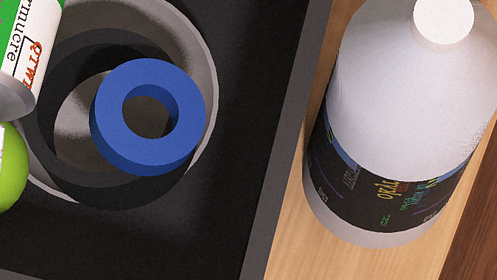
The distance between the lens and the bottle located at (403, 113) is 1.61m.
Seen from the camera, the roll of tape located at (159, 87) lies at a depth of 1.75m.
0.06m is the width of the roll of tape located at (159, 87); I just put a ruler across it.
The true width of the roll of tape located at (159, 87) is 0.06m.
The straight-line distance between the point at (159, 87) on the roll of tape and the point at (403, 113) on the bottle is 0.17m.
